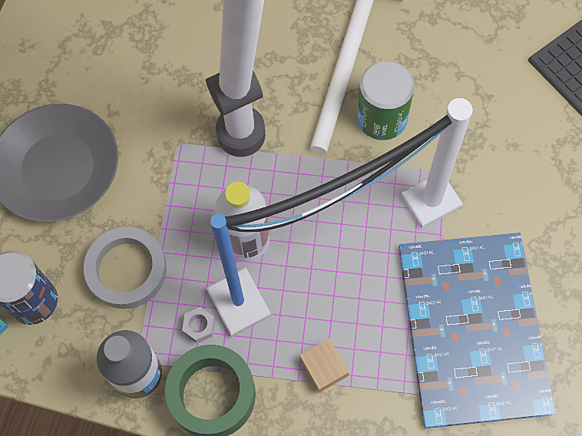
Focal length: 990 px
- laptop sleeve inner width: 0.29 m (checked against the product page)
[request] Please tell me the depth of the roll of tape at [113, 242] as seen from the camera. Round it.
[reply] 1.3 m
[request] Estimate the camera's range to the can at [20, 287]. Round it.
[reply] 1.2 m
